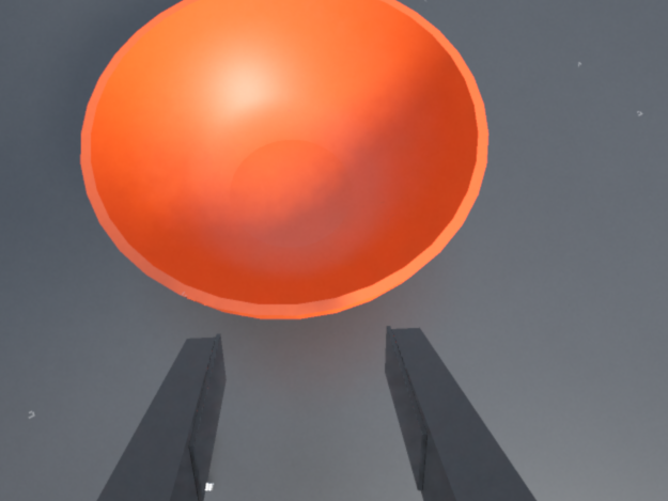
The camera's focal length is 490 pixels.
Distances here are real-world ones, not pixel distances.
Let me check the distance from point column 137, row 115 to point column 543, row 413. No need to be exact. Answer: ~18 centimeters
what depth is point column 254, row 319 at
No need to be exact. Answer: ~18 centimeters
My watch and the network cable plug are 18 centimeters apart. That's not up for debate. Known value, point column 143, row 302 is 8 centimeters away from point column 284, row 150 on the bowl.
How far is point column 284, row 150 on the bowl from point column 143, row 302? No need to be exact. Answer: 8 centimeters
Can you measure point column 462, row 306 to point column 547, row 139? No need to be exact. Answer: ~8 centimeters
